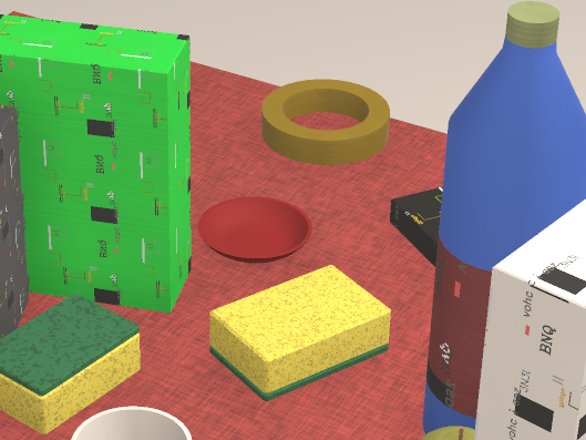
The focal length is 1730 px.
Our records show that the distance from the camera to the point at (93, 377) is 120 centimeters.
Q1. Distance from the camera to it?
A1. It's 120 centimeters.

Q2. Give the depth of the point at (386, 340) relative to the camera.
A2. 126.7 centimeters from the camera.

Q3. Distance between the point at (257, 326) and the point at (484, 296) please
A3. I get 20.1 centimeters.

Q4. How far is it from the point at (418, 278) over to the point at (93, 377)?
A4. It comes to 29 centimeters.

